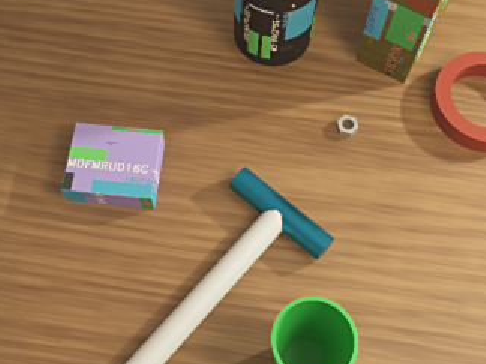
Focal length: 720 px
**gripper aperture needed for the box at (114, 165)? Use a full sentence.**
The box at (114, 165) measures 3.6 inches across.

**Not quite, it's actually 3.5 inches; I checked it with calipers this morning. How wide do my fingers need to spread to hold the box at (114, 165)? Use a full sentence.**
The width across the box at (114, 165) works out to 3.5 inches.

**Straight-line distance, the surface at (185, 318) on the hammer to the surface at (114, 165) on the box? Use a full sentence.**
The segment joining the surface at (185, 318) on the hammer and the surface at (114, 165) on the box has a length of 6.3 inches.

